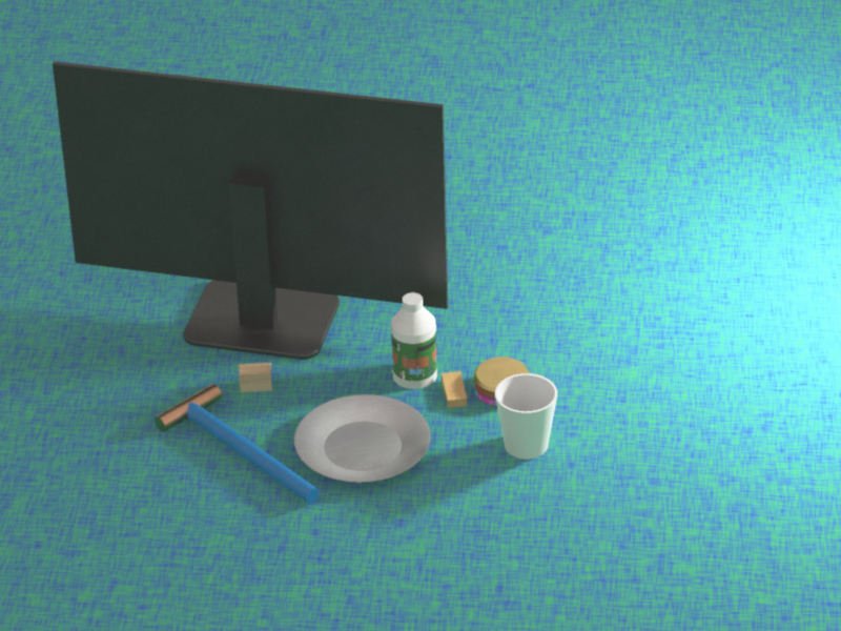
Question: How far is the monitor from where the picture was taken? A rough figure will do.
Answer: 4.5 meters

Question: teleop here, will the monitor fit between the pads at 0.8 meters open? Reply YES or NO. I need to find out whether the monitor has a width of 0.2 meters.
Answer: YES

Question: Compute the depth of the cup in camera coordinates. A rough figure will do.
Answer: 4.4 meters

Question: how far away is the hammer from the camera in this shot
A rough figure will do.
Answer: 4.5 meters

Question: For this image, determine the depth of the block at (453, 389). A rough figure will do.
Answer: 4.6 meters

